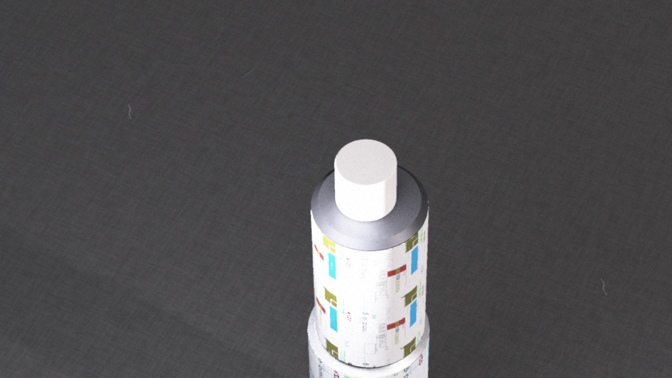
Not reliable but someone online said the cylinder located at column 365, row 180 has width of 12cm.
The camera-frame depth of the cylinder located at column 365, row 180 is 109.9cm.
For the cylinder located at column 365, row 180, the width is 3.3cm.
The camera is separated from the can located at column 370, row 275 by 113.1cm.
